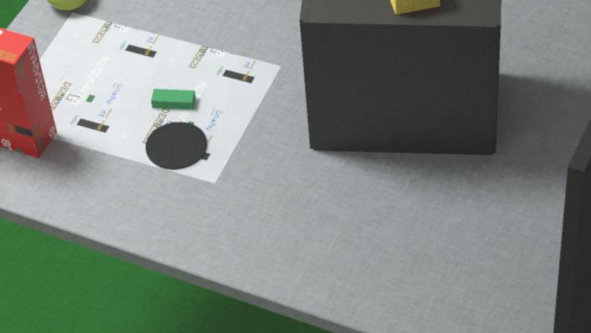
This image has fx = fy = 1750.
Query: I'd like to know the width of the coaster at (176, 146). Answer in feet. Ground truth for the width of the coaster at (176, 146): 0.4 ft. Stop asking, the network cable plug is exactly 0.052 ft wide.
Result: 0.4 ft
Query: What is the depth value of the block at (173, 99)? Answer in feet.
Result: 11.6 ft
